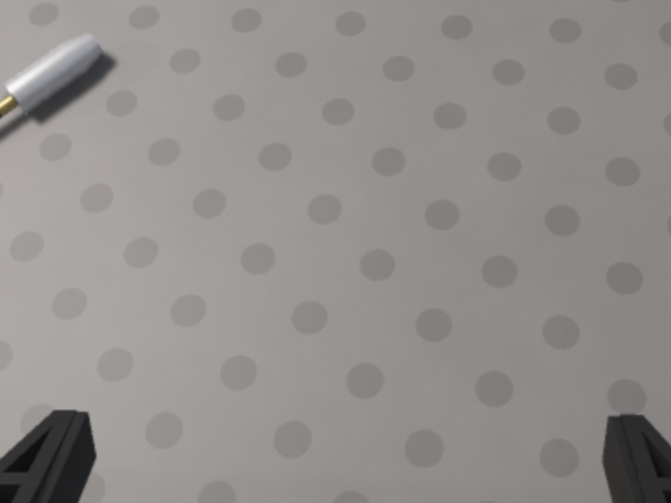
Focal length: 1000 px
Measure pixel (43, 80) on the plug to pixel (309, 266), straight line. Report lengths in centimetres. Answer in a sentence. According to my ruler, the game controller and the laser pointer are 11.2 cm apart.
The distance is about 8.8 cm.
